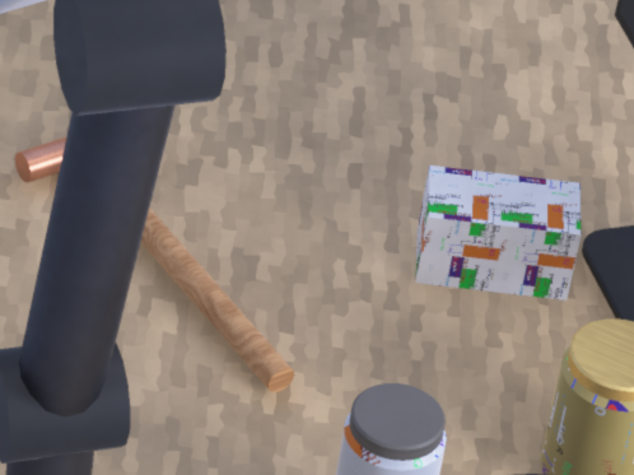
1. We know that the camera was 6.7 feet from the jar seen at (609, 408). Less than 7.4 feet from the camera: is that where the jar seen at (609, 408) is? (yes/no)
Yes
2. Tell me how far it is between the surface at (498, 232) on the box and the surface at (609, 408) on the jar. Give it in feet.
0.7 feet
